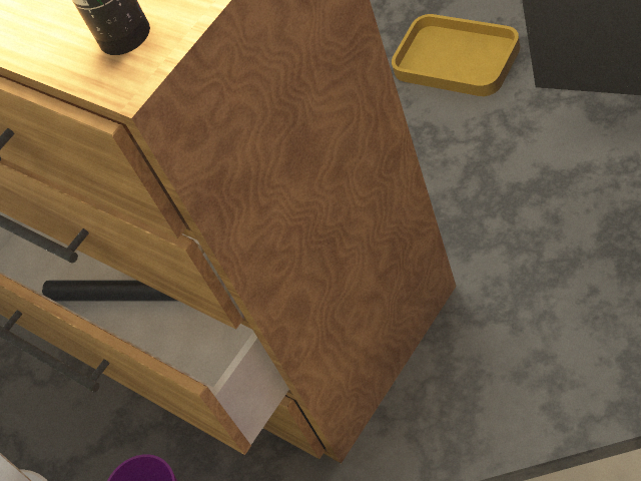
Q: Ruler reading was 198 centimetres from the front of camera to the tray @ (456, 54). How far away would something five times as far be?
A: 990 centimetres.
